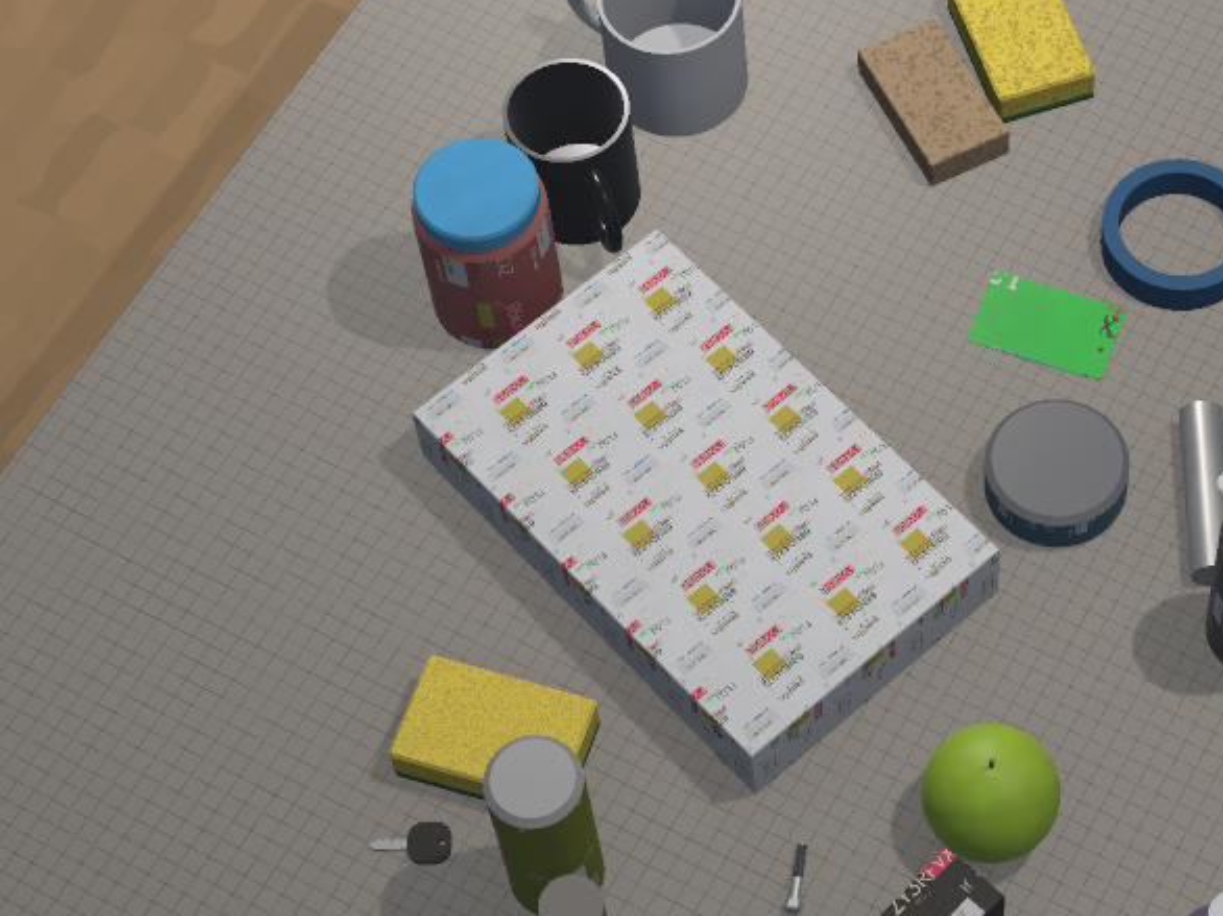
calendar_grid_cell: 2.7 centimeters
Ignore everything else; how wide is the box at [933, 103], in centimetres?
6

